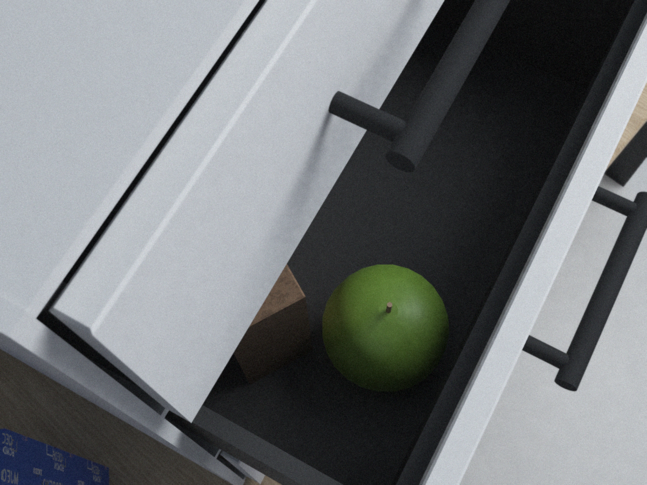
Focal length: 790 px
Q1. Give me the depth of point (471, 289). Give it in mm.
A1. 448 millimeters

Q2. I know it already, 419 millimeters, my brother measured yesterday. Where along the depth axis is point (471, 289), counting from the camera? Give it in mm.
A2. 419 millimeters

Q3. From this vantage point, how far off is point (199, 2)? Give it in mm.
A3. 183 millimeters

